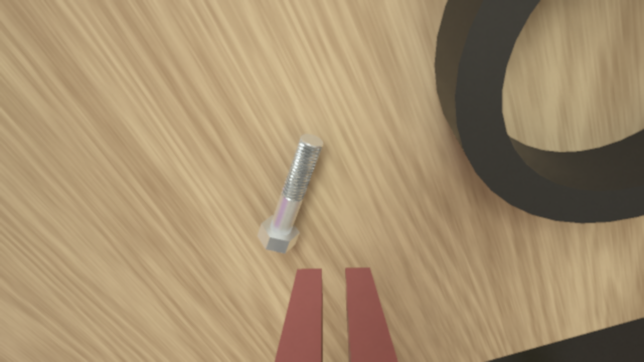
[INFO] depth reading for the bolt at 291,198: 0.16 metres
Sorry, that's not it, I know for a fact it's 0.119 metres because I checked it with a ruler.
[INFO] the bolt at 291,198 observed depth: 0.119 metres
